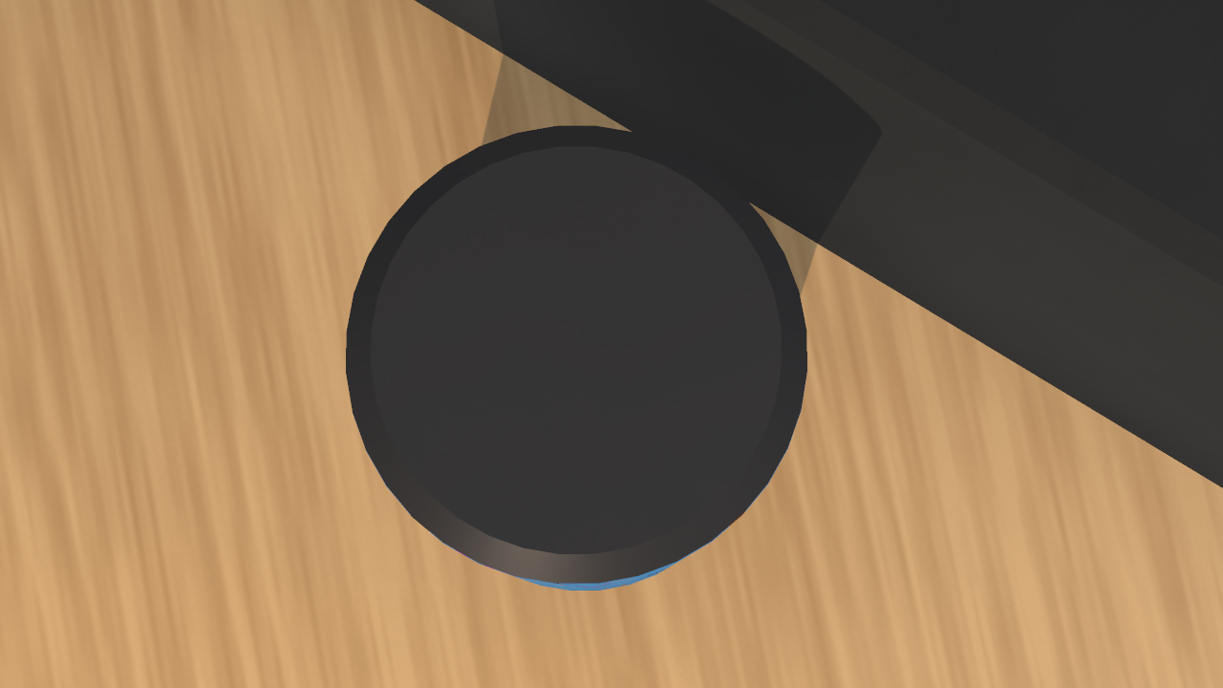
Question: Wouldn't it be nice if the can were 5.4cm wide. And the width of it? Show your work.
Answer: Distance ~ 29.1 cm
Opposite edges: (359, 277), (793, 432)
Apparent span = sqrt((793 - 359)**2 + (432 - 277)**2) = 461 px
Focal length ~ 2050 px
Real span = distance * apparent span / focal length = 29.1 * 461 / 2050 = 6.5 cm
